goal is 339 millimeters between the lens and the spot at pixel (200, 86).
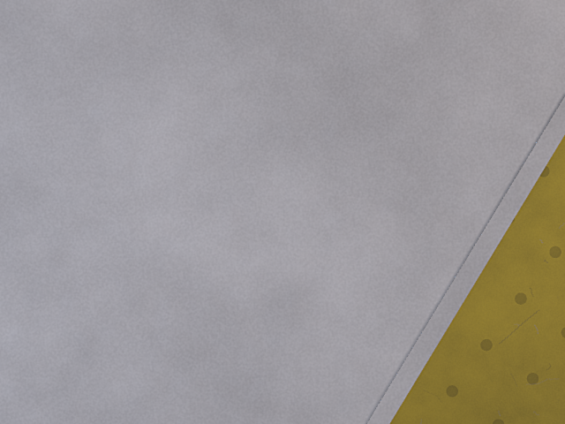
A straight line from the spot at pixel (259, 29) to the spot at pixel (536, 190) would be 607 millimeters long.
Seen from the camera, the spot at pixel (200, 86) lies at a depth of 468 millimeters.
